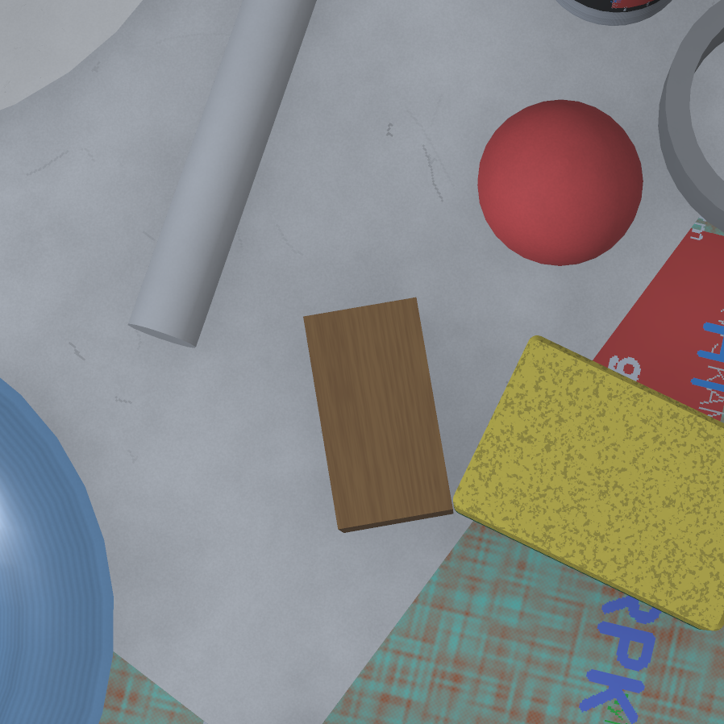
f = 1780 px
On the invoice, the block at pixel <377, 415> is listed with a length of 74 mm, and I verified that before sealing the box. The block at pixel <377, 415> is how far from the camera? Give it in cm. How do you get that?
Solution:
Physical size = 7.4 cm (given)
Endpoints: (359, 307), (396, 523)
Size in the image = sqrt((396 - 359)**2 + (523 - 307)**2) = 219 px
Distance = focal length * physical size / size in the image = 1780 * 7.4 / 219 = 60.1 cm
